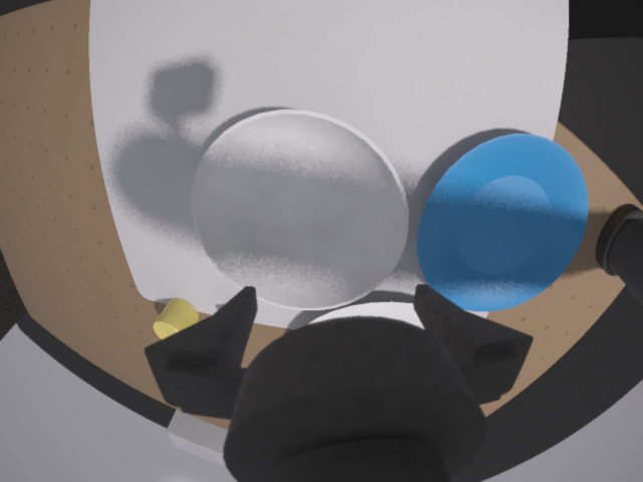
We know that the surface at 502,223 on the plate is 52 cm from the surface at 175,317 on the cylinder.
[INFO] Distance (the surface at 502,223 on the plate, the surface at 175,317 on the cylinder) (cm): 52
